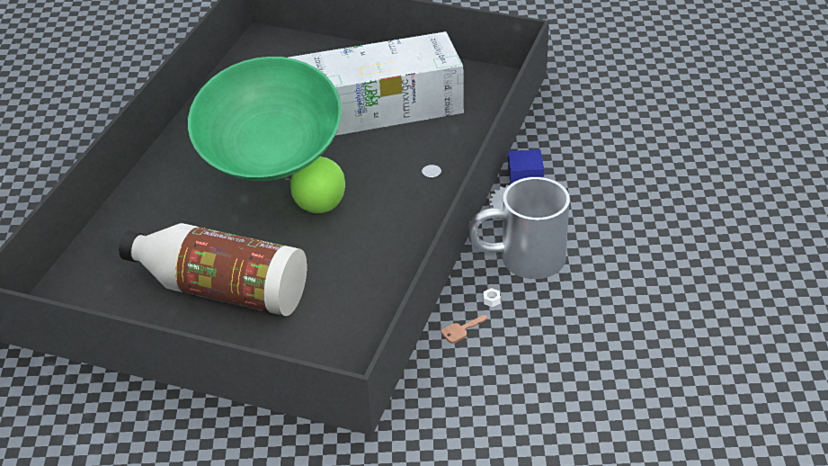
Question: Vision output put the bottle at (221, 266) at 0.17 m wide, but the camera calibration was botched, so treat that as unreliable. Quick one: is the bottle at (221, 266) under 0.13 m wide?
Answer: yes

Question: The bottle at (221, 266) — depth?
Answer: Its depth is about 1.2 m.

